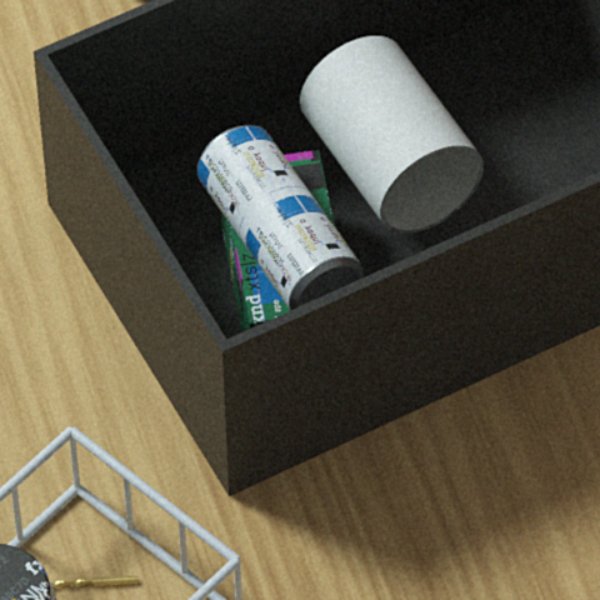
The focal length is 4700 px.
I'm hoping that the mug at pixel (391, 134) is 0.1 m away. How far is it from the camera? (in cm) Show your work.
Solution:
Actual span: about 7.6 cm
Edges: (344, 169), (438, 98)
Span in pixels = sqrt((438 - 344)^2 + (169 - 98)^2) = 118 px
Distance = focal length * actual span / span in pixels = 4700 * 7.6 / 118 = 302.7 cm
